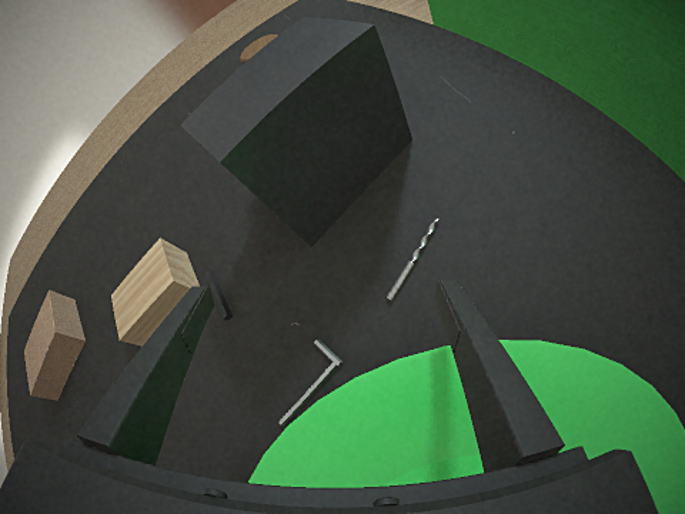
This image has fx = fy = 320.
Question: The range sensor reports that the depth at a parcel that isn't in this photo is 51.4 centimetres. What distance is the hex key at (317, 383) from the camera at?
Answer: ~16.4 centimetres

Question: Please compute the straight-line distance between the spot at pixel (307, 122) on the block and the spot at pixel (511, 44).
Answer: ~52.1 centimetres

